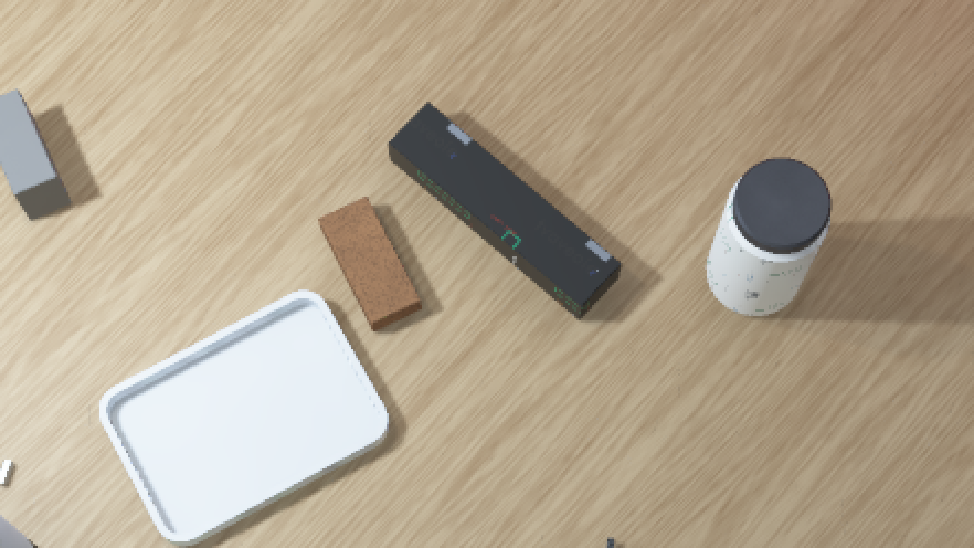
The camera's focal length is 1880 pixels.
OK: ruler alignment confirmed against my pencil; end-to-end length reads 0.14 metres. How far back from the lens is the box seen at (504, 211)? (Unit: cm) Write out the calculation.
Physical size: about 19.4 cm
Edges: (404, 127), (602, 293)
Size in the image = sqrt((602 - 404)^2 + (293 - 127)^2) = 258 px
Depth = focal length * physical size / size in the image = 1880 * 19.4 / 258 = 141.4 cm
